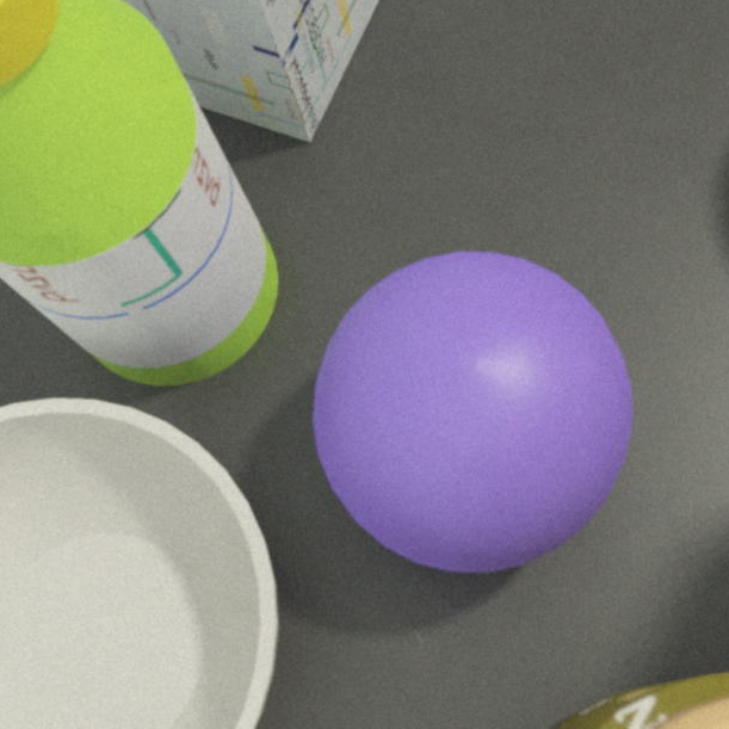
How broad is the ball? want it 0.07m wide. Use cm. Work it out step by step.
Depth ~ 21.1 cm
Edge pixels: (328, 345), (615, 477)
Apparent size = sqrt((615 - 328)**2 + (477 - 345)**2) = 316 px
Focal length ~ 1070 px
Real size = depth * apparent size / focal length = 21.1 * 316 / 1070 = 6.2 cm
